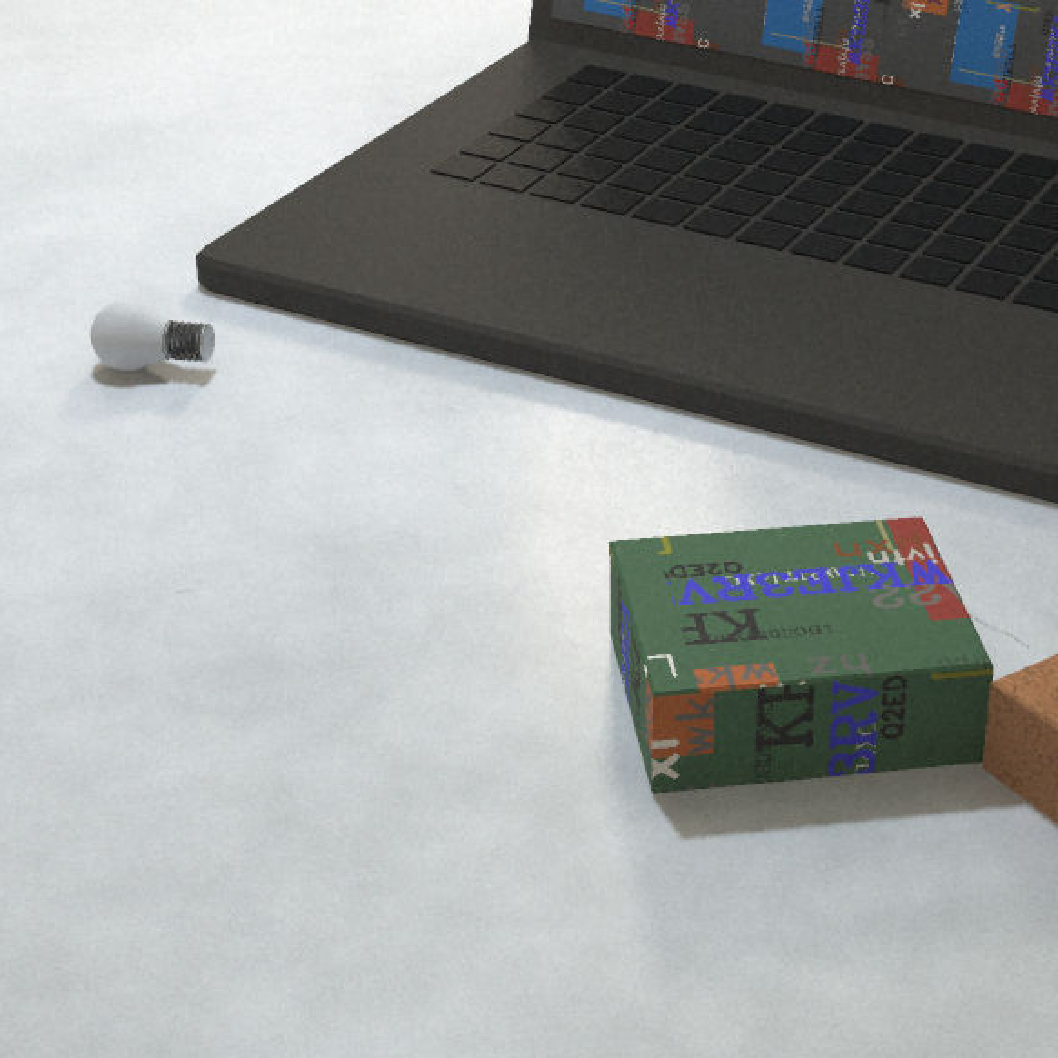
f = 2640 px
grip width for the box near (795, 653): 8.6 cm
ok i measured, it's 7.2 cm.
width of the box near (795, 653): 7.2 cm
